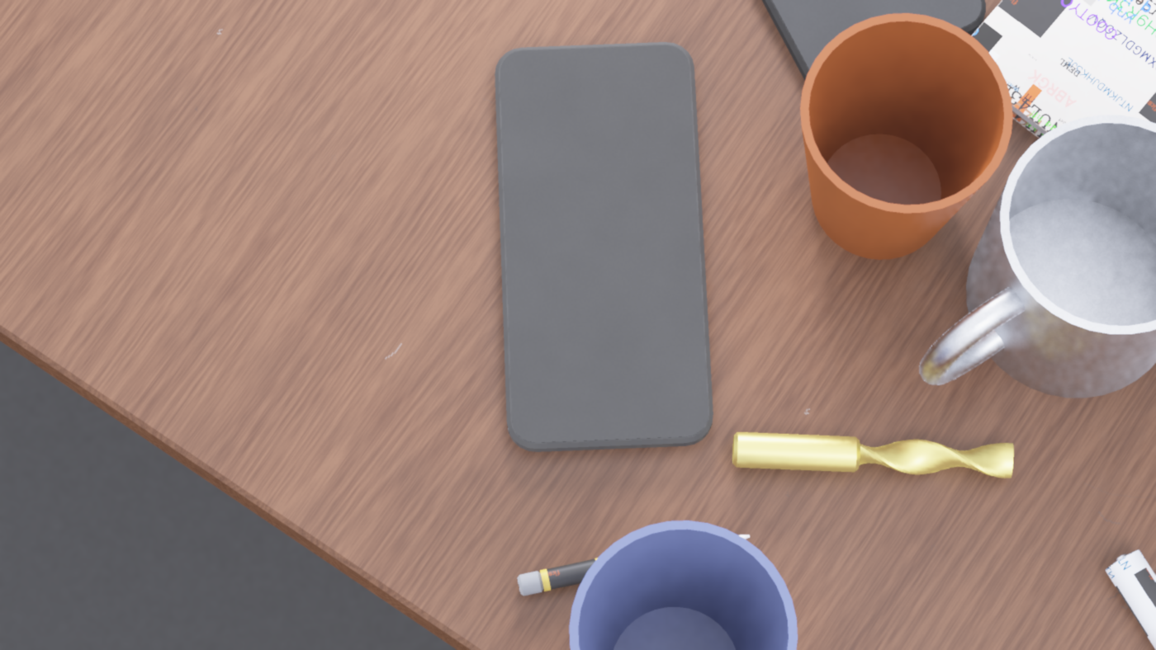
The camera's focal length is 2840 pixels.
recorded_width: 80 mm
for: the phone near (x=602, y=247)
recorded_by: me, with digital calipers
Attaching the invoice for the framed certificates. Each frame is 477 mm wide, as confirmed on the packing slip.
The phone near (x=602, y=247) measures 80 mm across.
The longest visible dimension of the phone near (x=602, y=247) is 167 mm.
